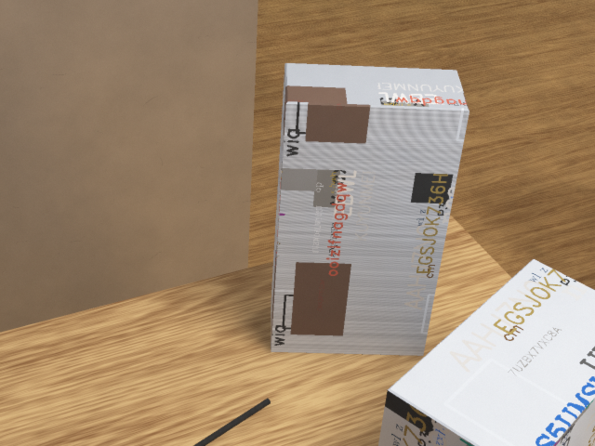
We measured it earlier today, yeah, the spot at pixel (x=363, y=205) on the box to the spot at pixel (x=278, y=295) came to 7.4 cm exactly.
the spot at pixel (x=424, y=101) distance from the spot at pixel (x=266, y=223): 136.8 cm
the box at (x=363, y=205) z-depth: 50.7 cm
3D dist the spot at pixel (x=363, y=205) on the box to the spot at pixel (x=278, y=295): 7.4 cm
